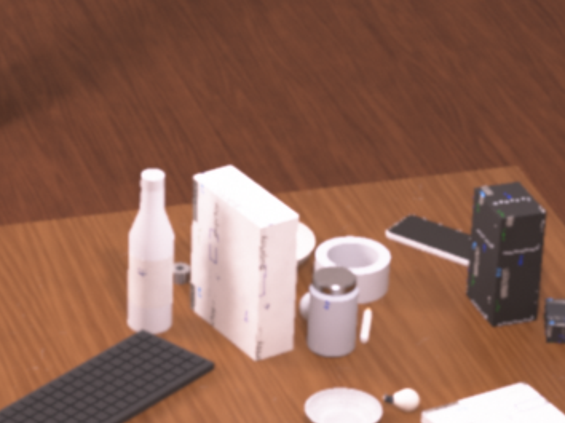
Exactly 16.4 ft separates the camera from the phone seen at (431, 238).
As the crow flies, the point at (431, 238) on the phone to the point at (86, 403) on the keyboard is 2.4 ft.
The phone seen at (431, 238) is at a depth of 16.4 ft.
